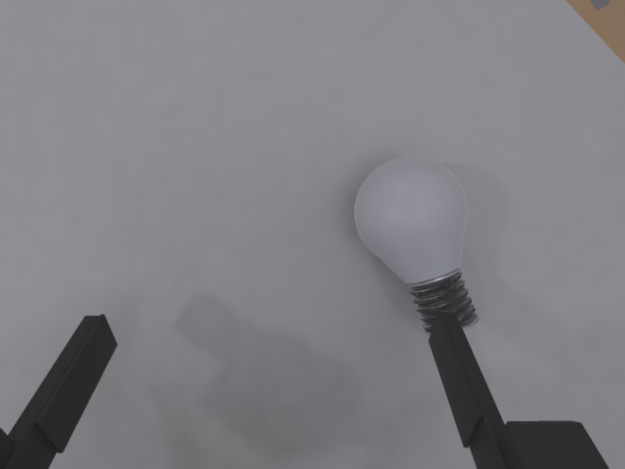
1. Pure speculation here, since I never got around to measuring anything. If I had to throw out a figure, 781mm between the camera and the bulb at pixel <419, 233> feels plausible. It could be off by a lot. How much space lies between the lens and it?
102mm
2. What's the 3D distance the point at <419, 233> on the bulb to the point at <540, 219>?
66mm
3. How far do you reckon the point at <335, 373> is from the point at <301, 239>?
46mm
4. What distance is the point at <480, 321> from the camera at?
134mm
